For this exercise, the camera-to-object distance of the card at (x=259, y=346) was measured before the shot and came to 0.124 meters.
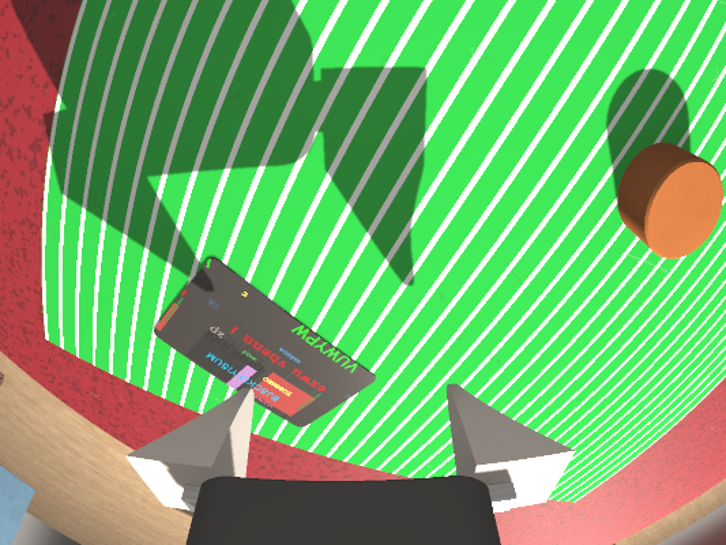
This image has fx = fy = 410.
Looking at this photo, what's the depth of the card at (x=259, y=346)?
0.124 meters.

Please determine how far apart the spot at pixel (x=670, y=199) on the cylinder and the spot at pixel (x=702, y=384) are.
0.128 meters.

